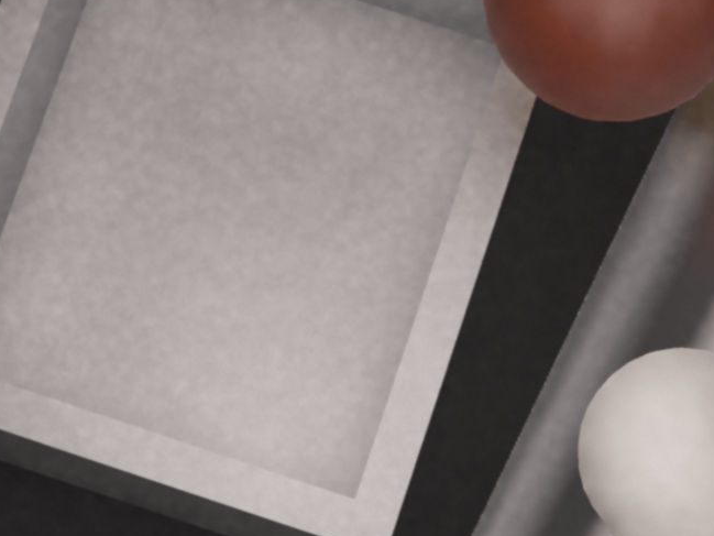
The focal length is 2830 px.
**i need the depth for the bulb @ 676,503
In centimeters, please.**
approximately 37.8 cm

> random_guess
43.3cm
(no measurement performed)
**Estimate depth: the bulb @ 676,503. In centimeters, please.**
approximately 37.8 cm

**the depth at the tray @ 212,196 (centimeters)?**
approximately 49.2 cm

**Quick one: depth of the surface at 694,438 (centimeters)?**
approximately 37.7 cm

